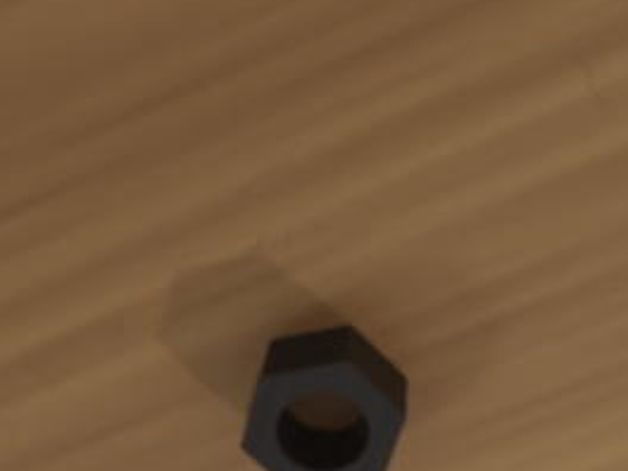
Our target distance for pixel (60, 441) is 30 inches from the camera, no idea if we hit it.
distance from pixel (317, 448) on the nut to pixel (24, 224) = 1.9 inches
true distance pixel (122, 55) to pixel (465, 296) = 2.1 inches
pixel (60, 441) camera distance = 8 inches
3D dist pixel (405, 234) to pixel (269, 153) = 0.8 inches
